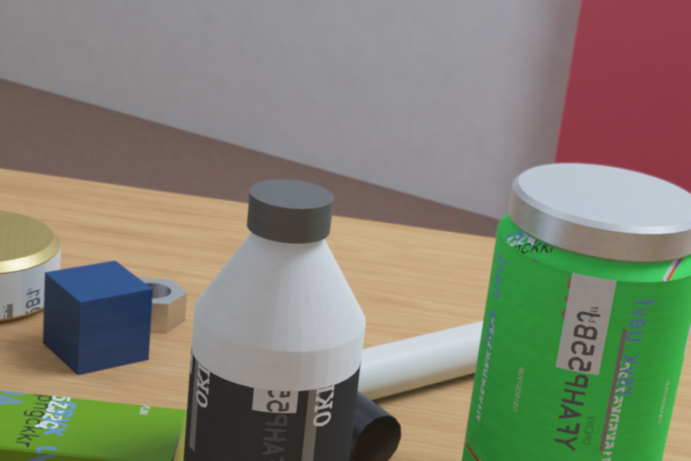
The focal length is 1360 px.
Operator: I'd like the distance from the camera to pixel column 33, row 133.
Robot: 3203 mm
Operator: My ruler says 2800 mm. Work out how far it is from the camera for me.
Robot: 2800 mm
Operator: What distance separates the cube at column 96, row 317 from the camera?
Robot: 573 mm
